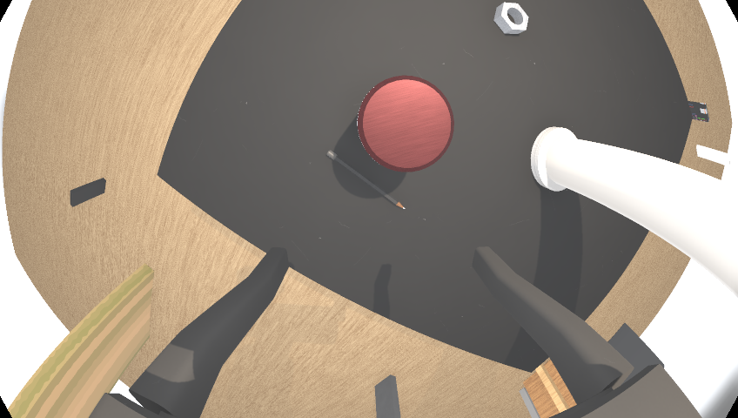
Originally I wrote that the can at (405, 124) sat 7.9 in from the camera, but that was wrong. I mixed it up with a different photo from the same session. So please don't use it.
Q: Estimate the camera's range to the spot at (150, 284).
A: 46.4 in
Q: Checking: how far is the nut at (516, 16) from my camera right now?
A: 8.9 in
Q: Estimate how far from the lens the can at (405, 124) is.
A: 7 in
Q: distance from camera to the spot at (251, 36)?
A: 9.4 in
